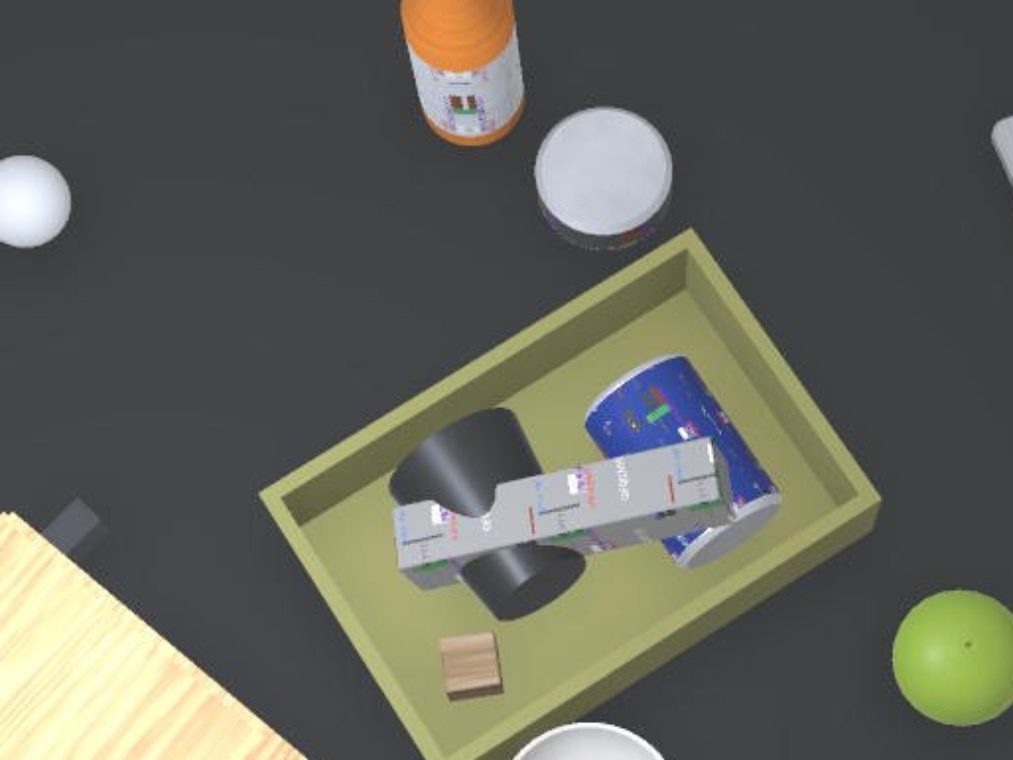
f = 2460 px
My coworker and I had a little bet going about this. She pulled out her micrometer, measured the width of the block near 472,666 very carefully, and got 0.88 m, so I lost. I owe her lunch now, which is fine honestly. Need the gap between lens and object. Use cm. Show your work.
0.88 m can't be right, so I'll go by the picture.
True size ≈ 3.2 cm
Edge pixels: (444, 670), (499, 661)
Size in pixels = √((499 - 444)² + (670 - 661)²) = 56 px
Depth = focal length × true size / size in pixels = 2460 × 3.2 / 56 = 140.6 cm
